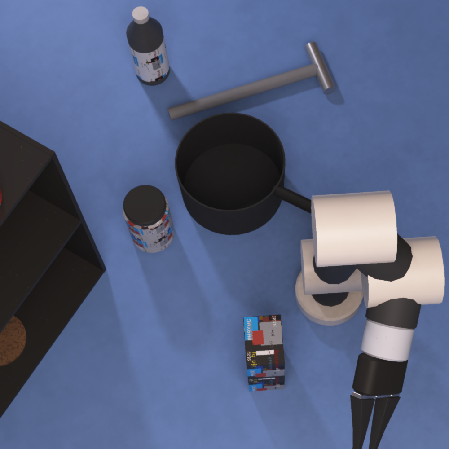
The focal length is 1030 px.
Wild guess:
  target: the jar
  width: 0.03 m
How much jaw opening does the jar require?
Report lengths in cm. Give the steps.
Distance from the camera: about 181.8 cm
Endpoints: (126, 224), (170, 213)
Apparent size = sqrt((170 - 126)^2 + (224 - 213)^2) = 45 px
Physical size = distance from the camera * apparent size / focal length = 181.8 * 45 / 1030 = 7.9 cm
